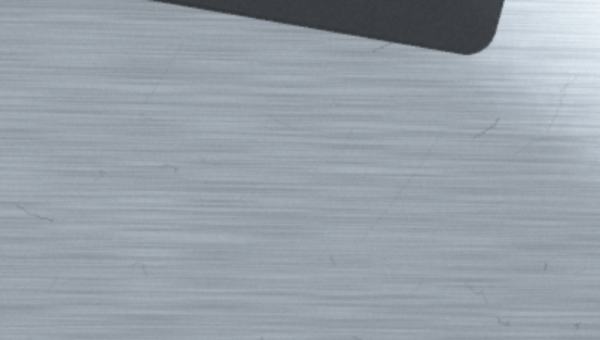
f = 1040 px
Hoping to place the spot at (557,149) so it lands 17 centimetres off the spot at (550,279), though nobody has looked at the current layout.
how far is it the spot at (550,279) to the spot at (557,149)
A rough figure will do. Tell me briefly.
From the spot at (550,279) to the spot at (557,149) it is 6 centimetres.

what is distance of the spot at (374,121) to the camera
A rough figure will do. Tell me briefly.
The spot at (374,121) sits 43 centimetres from the camera.

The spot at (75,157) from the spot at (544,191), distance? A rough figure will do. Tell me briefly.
Straight-line distance, the spot at (75,157) to the spot at (544,191): 20 centimetres.

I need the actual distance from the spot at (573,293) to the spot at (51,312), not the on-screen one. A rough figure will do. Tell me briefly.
Measured point to point, the spot at (573,293) and the spot at (51,312) are 23 centimetres apart.

